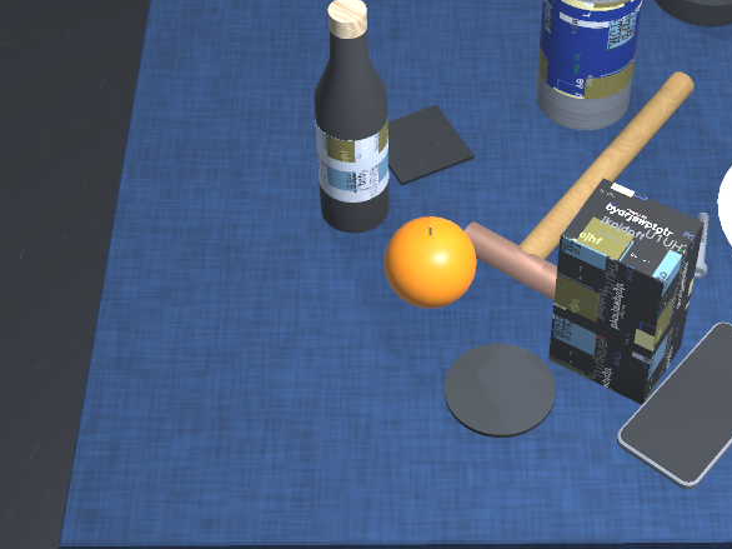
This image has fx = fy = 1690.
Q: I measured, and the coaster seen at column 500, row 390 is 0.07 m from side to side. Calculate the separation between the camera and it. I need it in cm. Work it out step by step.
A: Physical size ≈ 7.0 cm (your figure)
Edges: (445, 390), (555, 390)
Size in the image = 555 - 445 = 110 px
Depth = focal length * physical size / size in the image = 1690 * 7.0 / 110 = 107.5 cm
